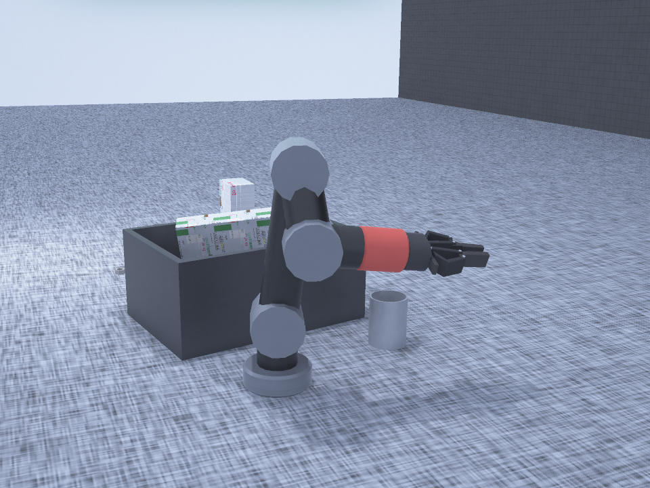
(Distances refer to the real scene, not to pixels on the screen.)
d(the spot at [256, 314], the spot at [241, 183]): 77.5 centimetres.
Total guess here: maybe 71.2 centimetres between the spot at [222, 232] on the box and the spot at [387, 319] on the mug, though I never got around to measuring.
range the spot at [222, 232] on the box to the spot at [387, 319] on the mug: 33.6 centimetres.
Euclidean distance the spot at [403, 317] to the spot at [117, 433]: 52.1 centimetres.
